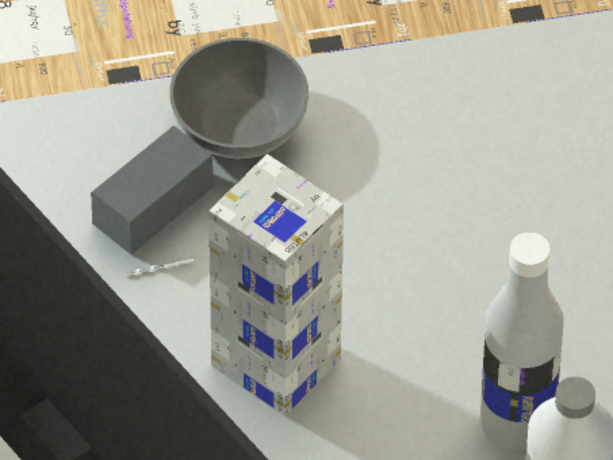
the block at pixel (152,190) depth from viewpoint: 4.01 metres
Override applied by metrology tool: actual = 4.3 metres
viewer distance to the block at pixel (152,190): 4.3 metres
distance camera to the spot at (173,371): 3.6 metres
